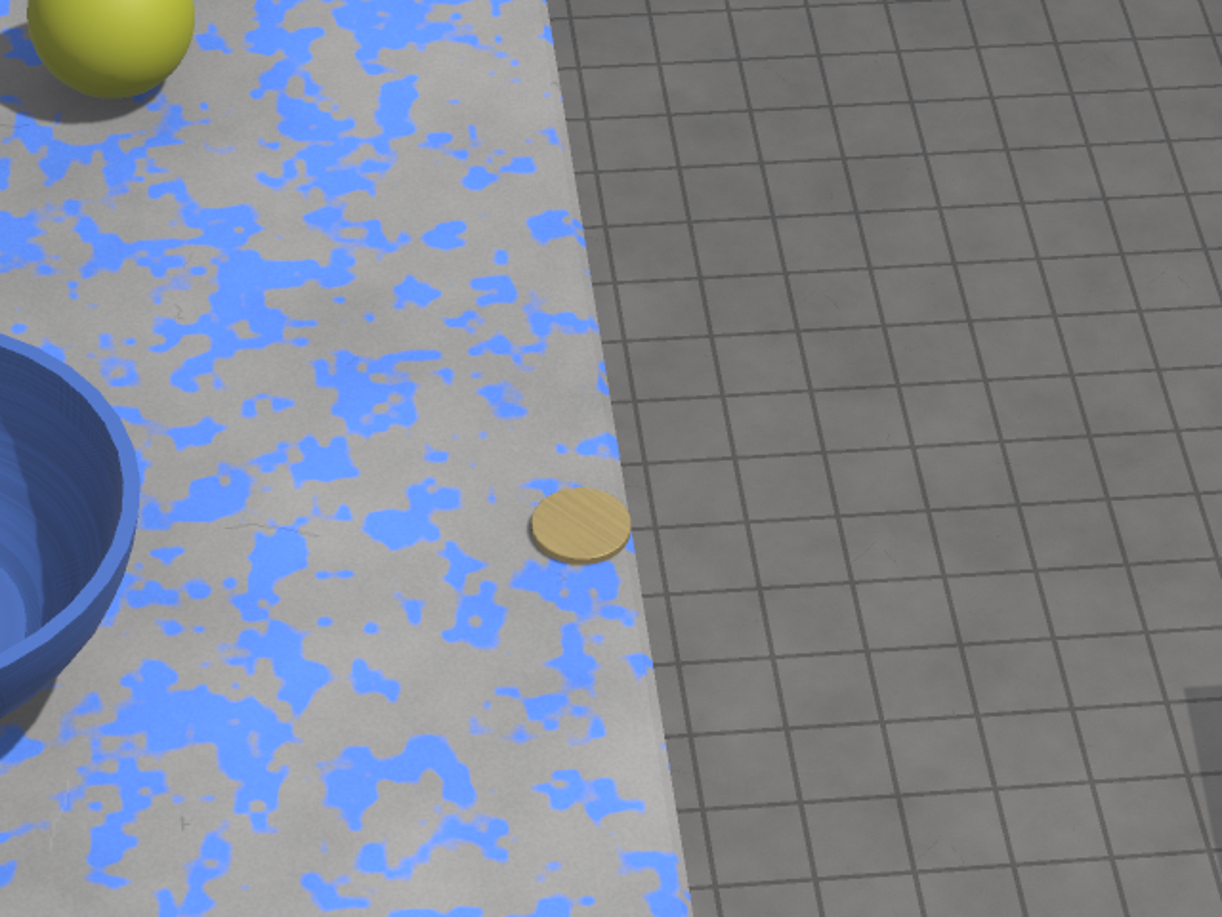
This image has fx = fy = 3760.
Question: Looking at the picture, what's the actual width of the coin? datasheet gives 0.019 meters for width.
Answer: I'll go with the given 0.019 meters.

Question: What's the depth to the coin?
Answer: Depth: 0.719 meters.

